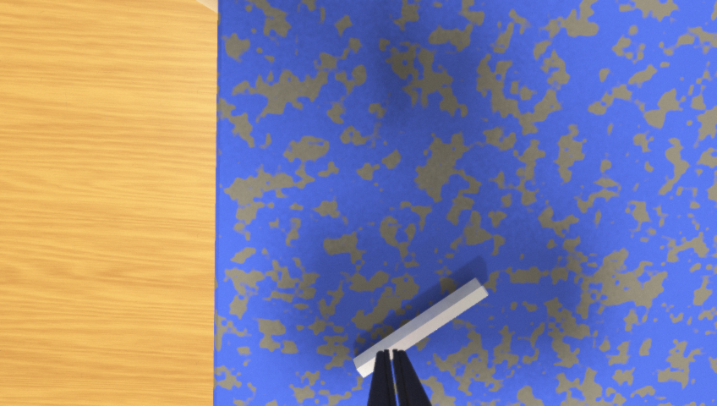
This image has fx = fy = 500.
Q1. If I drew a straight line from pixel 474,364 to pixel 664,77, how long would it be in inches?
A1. 5.2 inches

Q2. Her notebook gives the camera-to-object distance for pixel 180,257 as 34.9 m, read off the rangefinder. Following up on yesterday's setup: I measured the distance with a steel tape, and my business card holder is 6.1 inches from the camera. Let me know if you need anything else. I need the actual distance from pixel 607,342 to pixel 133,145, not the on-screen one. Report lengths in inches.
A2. 31.9 inches

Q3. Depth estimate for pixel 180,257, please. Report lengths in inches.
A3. It looks closer to 34.9 inches, so I'd double-check that 34.9 m.

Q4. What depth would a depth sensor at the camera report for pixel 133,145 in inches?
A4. 33 inches

